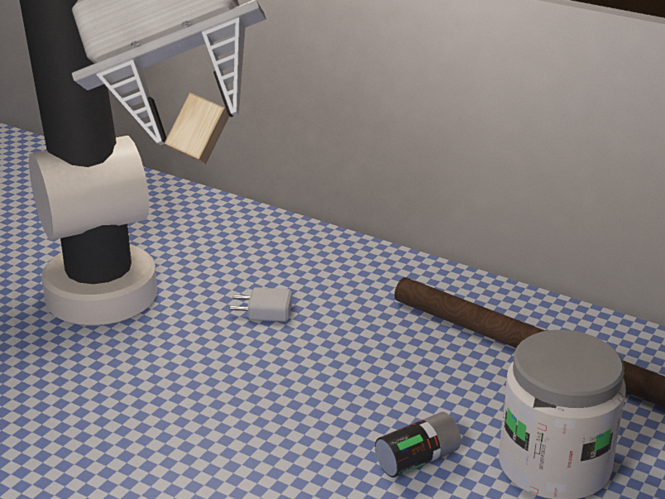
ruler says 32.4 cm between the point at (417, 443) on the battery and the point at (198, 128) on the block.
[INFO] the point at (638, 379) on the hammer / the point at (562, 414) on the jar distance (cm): 17.1
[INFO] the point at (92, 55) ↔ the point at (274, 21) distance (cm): 76.5
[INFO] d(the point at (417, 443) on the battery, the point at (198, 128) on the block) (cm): 32.4
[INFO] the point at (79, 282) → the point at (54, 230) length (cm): 7.4
